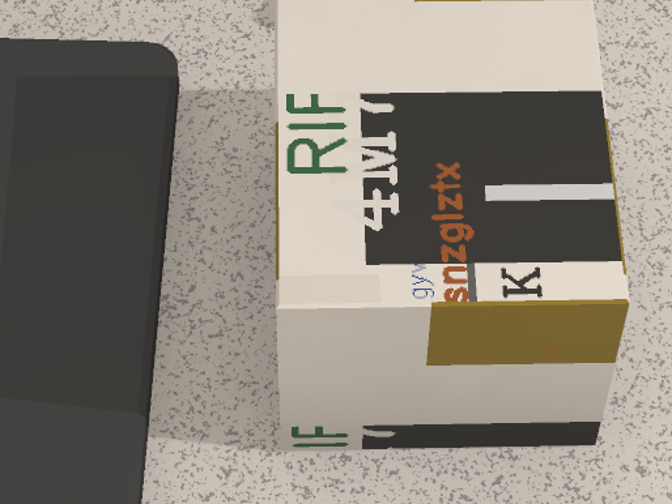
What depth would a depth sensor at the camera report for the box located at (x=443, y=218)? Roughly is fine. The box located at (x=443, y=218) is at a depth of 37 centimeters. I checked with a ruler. 37 centimeters
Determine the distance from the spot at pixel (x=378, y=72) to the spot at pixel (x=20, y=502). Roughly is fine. approximately 11 centimeters
